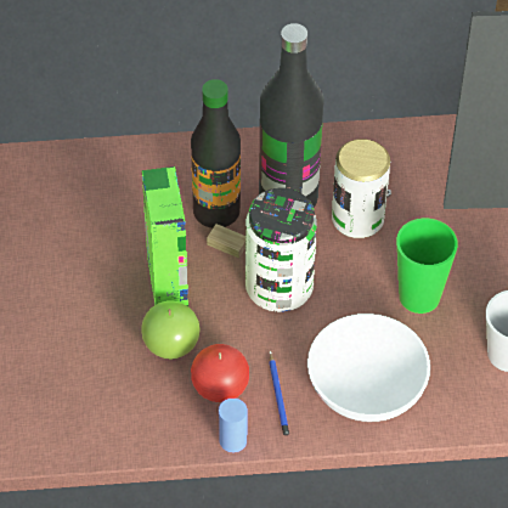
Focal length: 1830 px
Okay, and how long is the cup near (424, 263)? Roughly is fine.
Roughly 0.1 m.
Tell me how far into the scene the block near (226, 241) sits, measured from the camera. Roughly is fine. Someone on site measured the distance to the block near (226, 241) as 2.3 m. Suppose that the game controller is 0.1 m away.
Depth: 2.3 m.
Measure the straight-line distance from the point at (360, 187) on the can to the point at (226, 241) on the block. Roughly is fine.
0.2 m
